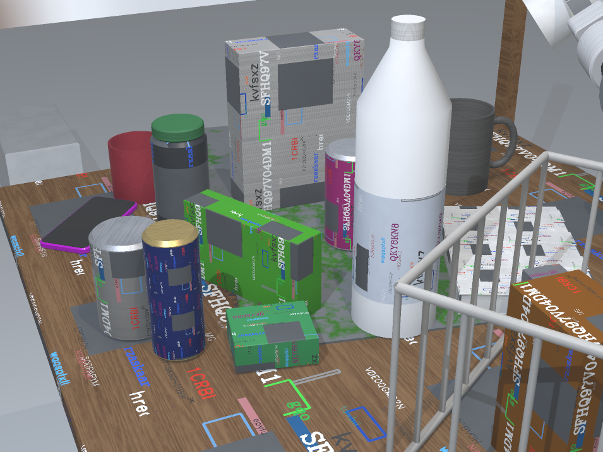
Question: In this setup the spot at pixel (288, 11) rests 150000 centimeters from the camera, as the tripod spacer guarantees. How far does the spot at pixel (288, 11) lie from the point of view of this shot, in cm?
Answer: I think there's been a mix-up: it looks like 549.1 centimeters, not 150000 centimeters.

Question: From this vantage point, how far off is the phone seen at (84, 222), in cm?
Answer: 112.8 centimeters

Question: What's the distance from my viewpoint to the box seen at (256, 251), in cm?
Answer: 93.2 centimeters

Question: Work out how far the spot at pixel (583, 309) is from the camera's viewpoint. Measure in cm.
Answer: 65.9 centimeters

